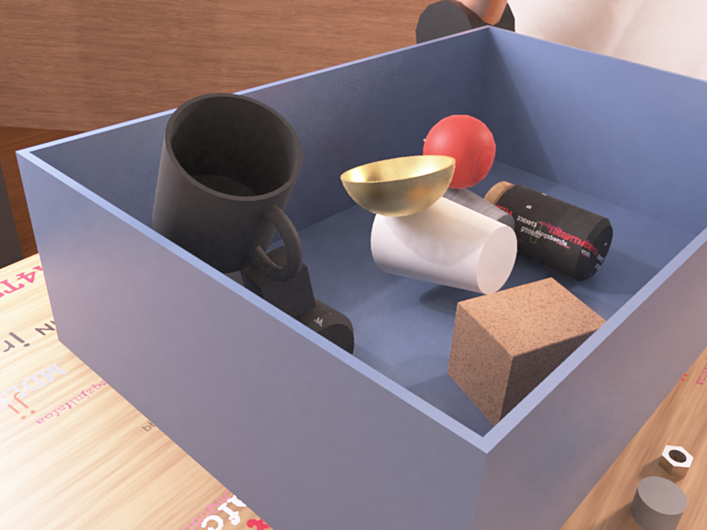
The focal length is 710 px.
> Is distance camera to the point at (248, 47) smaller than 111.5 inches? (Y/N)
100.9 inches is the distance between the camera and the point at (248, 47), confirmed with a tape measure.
Y
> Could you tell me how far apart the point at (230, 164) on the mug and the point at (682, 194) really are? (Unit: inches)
Roughly 17.5 inches
